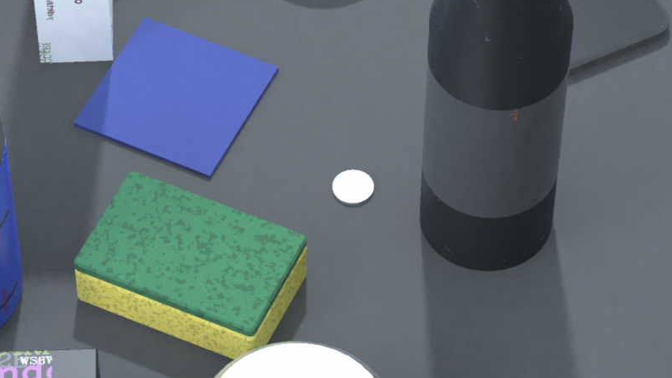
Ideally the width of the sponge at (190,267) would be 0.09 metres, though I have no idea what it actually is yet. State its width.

0.06 metres

